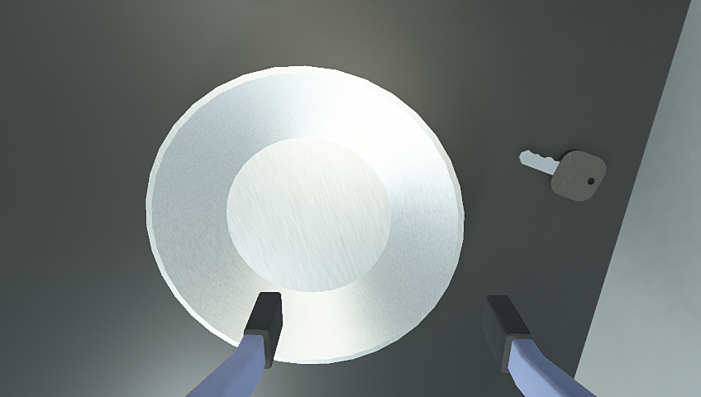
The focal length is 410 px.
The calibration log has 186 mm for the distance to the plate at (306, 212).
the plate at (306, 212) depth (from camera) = 186 mm
